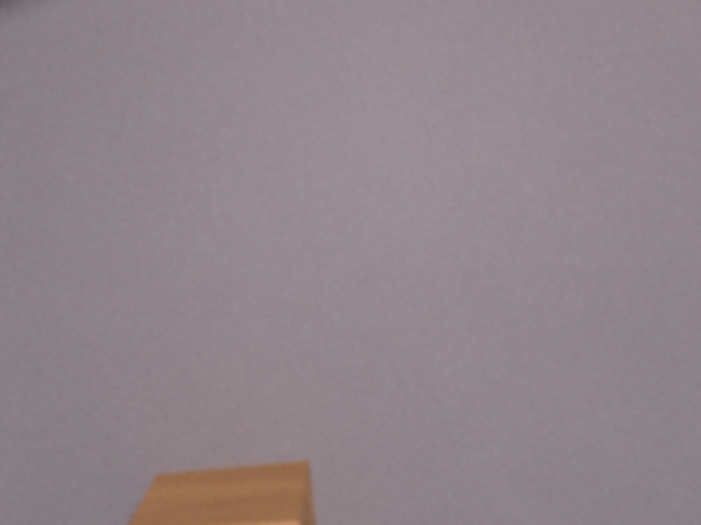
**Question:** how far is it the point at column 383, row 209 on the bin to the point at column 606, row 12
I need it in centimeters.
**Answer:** Between the point at column 383, row 209 on the bin and the point at column 606, row 12, the distance is 3.8 cm.

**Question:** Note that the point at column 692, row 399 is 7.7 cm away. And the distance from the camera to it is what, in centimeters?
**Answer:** The point at column 692, row 399 is at a depth of 7.7 cm.

